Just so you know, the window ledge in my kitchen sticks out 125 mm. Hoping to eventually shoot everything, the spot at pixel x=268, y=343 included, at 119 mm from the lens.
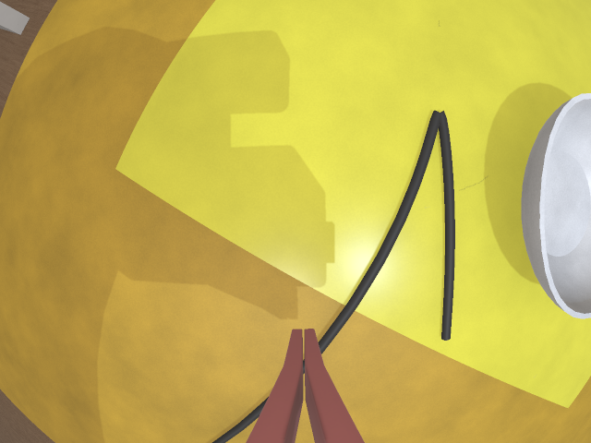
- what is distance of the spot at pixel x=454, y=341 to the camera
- 144 mm from the camera.
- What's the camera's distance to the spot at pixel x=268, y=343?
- Maybe 149 mm.
